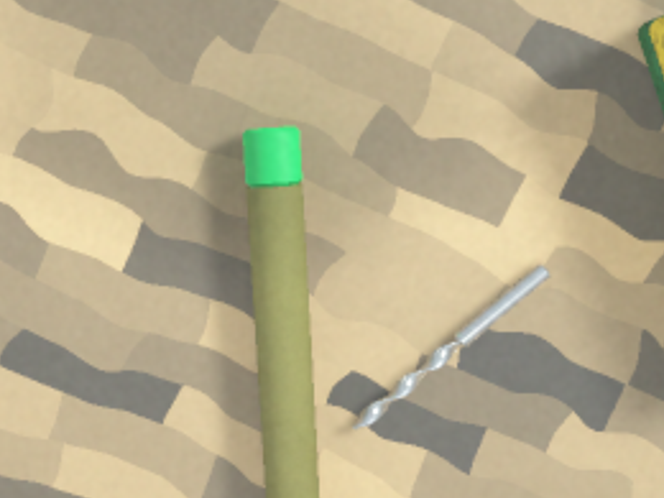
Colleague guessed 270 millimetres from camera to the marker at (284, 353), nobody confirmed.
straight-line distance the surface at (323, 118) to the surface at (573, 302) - 81 millimetres
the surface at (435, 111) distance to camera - 237 millimetres
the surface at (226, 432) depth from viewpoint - 243 millimetres
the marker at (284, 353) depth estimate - 227 millimetres
